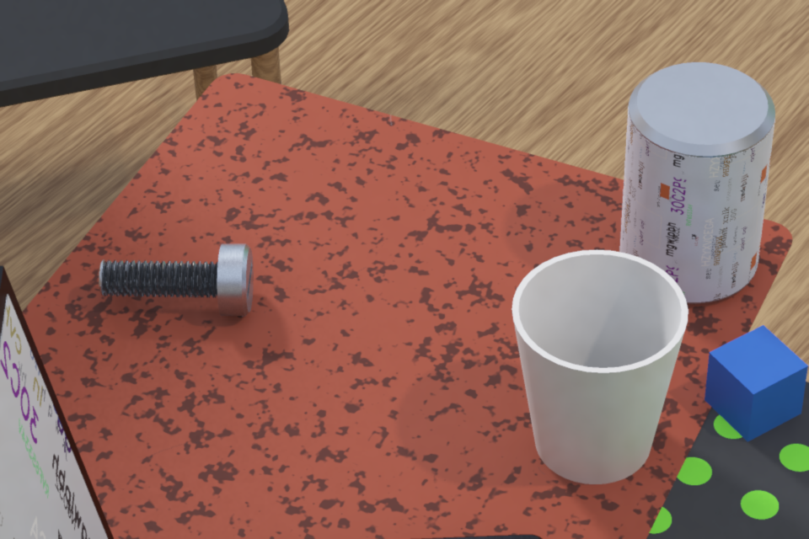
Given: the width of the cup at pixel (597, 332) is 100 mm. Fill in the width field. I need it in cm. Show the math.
Physical size = 10.0 cm (from the question)
So the width is 10.0 cm.
